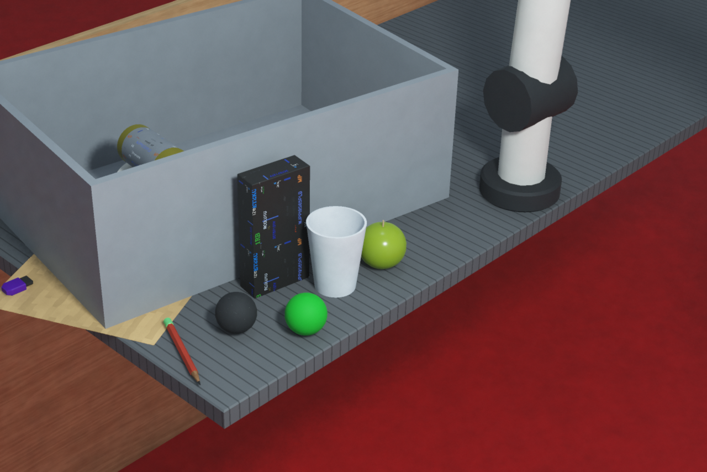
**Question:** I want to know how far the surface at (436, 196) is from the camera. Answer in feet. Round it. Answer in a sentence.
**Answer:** I'd estimate 6 feet.

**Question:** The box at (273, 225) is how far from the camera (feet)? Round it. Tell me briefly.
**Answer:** Estimated at 6 feet.

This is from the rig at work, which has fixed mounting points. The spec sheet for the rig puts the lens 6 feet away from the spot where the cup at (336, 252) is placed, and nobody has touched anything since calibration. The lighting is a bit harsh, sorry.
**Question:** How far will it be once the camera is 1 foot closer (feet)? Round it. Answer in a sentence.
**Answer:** That comes to 5 feet.

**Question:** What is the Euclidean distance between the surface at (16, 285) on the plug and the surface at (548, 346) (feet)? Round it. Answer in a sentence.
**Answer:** I get 6 feet.

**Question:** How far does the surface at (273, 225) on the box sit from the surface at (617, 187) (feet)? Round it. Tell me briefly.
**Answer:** 8 feet

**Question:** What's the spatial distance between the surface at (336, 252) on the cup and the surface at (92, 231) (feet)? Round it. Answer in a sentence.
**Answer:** It comes to 1 foot.

